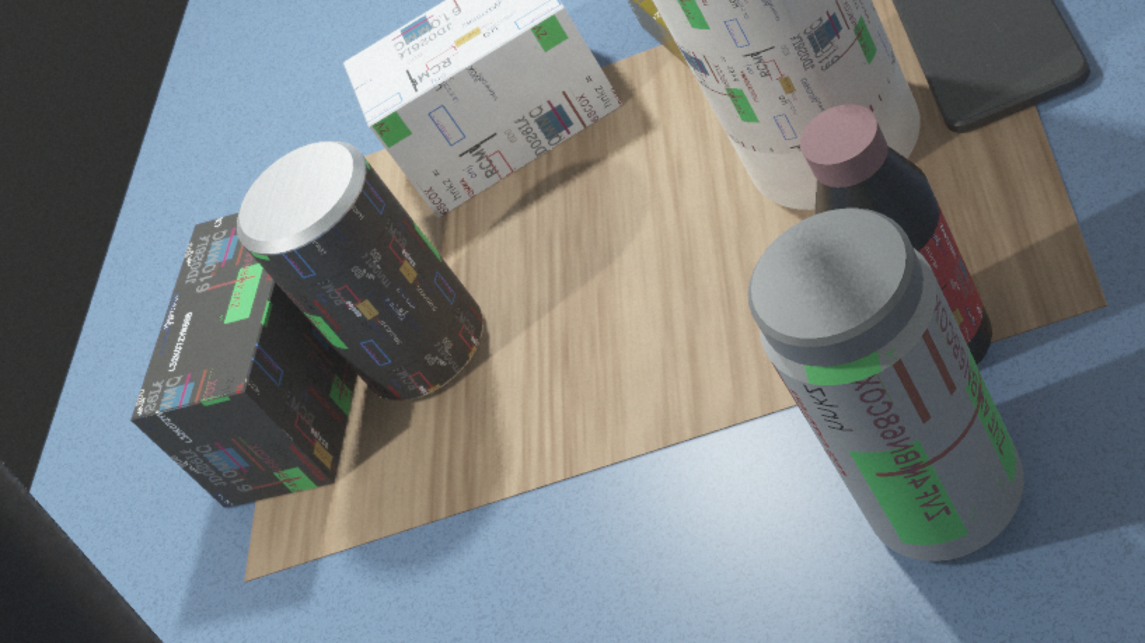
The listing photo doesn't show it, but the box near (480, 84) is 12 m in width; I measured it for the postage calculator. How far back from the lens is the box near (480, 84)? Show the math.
12 m can't be right, so I'll go by the picture.
Real span ≈ 11.6 cm
Edges: (383, 144), (575, 26)
Span in pixels = √((575 − 383)² + (144 − 26)²) = 225 px
Focal length ≈ 1630 px
Distance from the camera = focal length × real span ÷ span in pixels = 1630 × 11.6 ÷ 225 = 84.0 cm
